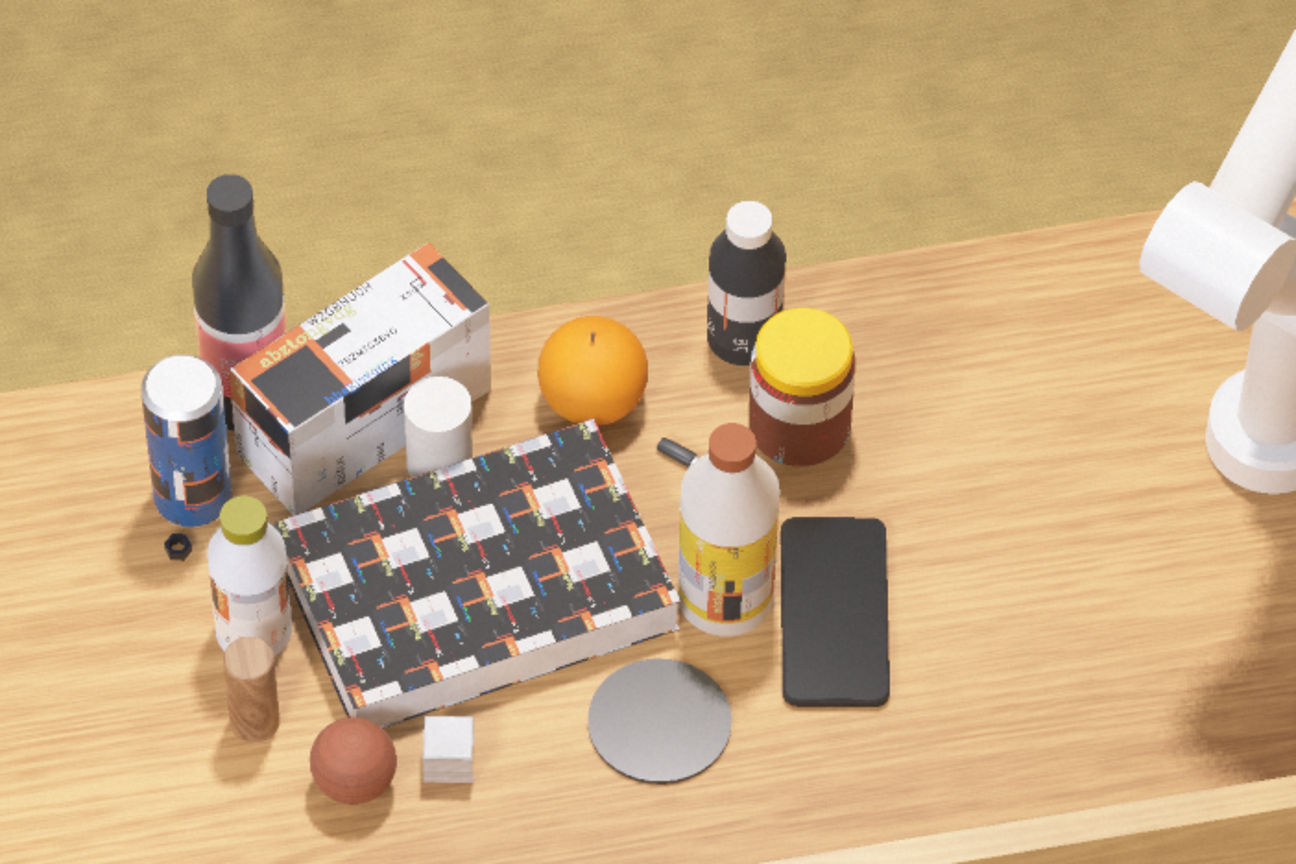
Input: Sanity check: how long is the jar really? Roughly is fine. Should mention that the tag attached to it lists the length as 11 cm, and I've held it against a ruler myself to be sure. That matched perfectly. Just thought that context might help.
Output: 11 cm.
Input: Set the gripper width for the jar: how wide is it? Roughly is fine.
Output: 7 cm.
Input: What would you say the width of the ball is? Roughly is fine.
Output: 6 cm.
